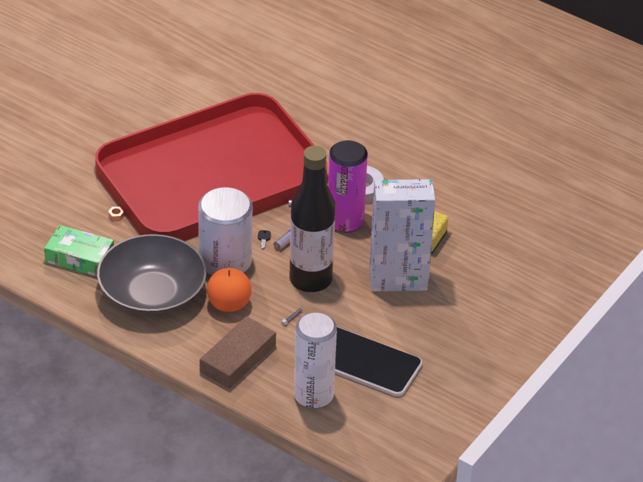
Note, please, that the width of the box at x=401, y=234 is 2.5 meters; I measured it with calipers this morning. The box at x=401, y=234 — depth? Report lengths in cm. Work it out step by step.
2.5 meters can't be right, so I'll go by the picture.
Real size ≈ 8.3 cm
Opposite edges: (371, 233), (432, 237)
Size in the image = √((432 - 371)² + (237 - 233)²) = 61 px
Focal length ≈ 2600 px
Depth = focal length × real size / size in the image = 2600 × 8.3 / 61 = 353.8 cm
